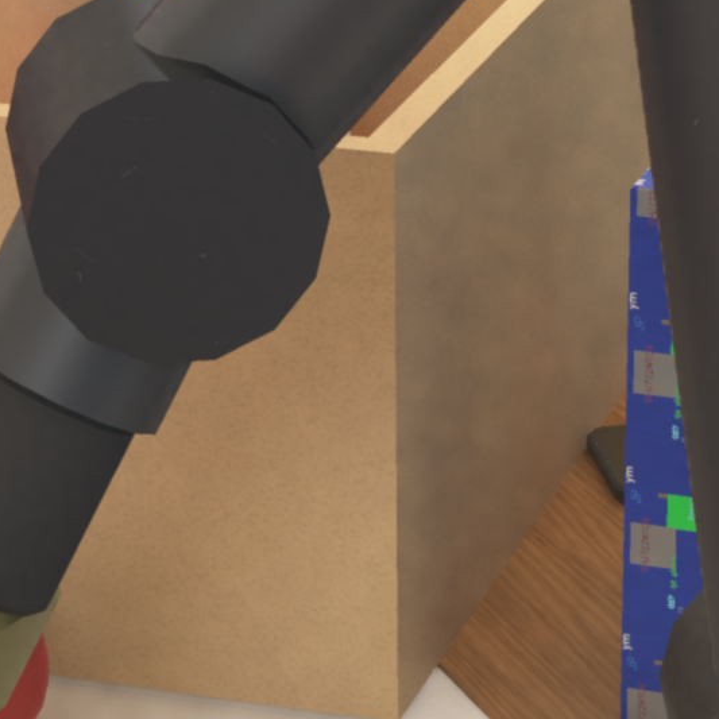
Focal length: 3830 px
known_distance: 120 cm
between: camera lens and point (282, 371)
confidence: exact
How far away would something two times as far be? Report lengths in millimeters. 2400
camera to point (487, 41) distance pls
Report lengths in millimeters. 1268
